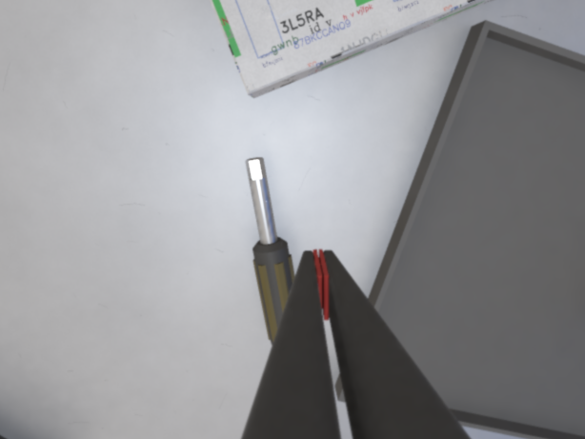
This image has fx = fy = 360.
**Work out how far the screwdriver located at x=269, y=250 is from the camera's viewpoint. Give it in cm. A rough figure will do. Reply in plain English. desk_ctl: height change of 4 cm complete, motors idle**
19 cm.

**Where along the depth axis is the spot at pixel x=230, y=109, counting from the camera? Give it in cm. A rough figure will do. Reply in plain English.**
Approximately 19 cm.

